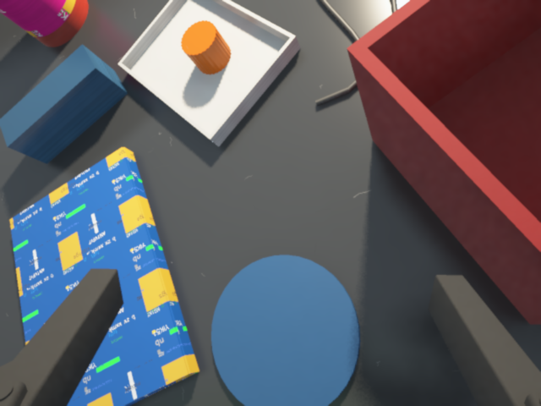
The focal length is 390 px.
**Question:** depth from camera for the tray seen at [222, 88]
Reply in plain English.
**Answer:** Its depth is about 29 cm.

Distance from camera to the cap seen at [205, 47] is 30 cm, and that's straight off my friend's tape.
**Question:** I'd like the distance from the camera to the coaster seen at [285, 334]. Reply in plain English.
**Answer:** 24 cm.

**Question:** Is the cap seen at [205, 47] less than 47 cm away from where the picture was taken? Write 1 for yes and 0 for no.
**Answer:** 1

